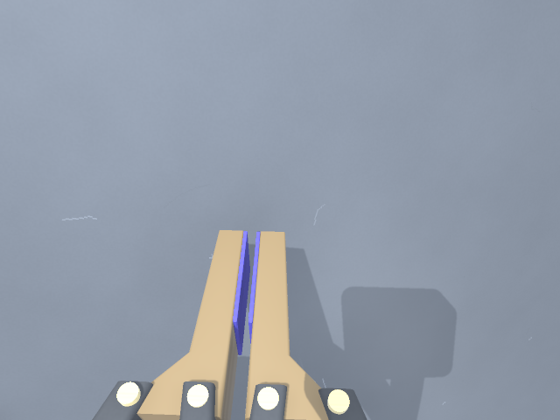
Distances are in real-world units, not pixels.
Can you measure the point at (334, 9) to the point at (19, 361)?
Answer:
16 centimeters.
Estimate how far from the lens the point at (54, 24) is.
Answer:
10.2 centimeters.
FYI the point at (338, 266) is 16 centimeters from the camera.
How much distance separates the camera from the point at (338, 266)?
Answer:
16 centimeters.
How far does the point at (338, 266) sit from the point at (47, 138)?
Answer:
11.1 centimeters.
